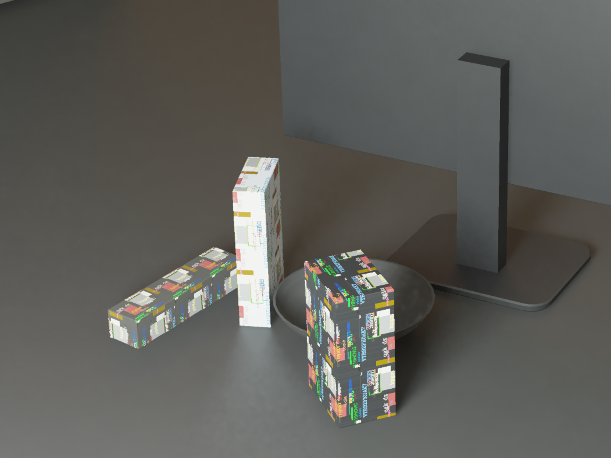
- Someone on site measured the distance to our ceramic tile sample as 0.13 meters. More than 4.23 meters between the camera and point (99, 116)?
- No.
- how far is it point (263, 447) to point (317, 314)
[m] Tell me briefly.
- About 0.15 meters.
